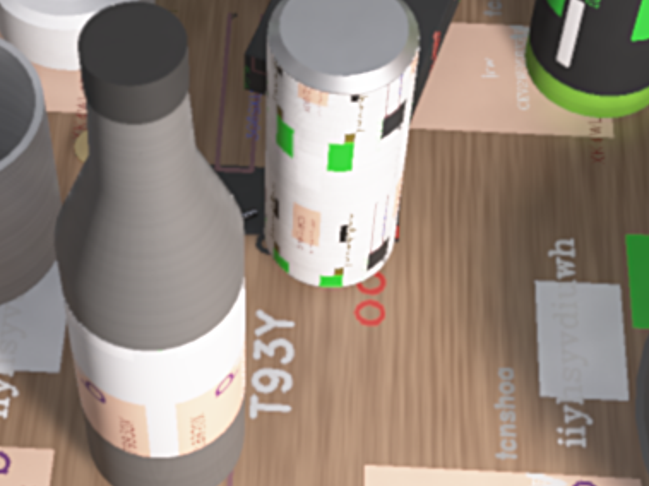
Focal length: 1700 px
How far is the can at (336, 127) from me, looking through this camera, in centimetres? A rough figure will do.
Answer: 60
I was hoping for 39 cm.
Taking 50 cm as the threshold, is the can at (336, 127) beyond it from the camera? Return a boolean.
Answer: True
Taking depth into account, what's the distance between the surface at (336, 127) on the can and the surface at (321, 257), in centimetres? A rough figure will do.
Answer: 8
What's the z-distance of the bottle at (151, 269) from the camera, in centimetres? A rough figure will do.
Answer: 51
